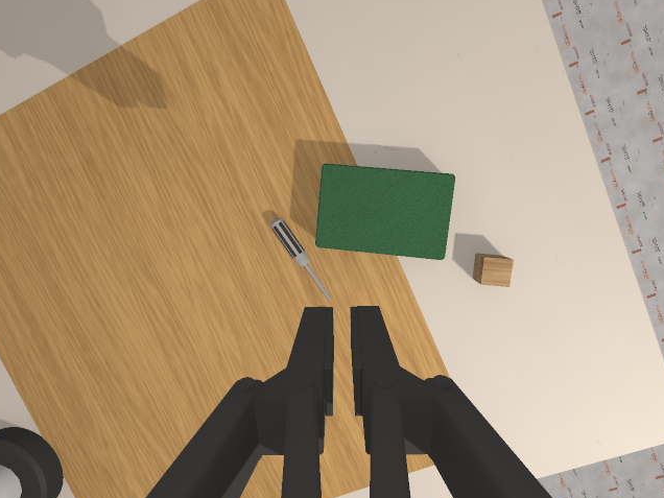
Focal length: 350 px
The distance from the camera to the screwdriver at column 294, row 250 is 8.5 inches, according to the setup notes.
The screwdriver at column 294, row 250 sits 8.5 inches from the camera.
